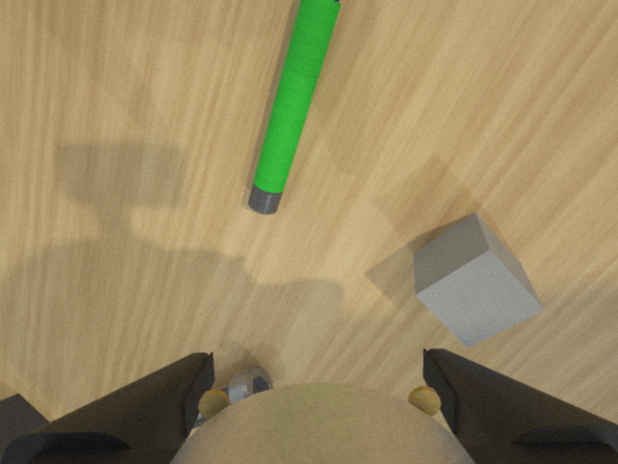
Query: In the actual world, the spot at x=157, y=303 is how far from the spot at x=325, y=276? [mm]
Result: roughly 100 millimetres
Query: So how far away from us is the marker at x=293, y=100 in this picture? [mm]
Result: roughly 137 millimetres
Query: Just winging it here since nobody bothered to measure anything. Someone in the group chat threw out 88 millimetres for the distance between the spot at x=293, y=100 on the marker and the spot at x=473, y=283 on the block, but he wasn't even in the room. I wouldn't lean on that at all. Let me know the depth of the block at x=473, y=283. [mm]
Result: roughly 134 millimetres
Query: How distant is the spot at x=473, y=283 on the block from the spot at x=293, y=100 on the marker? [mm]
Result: roughly 90 millimetres
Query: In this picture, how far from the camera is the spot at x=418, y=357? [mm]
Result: roughly 193 millimetres
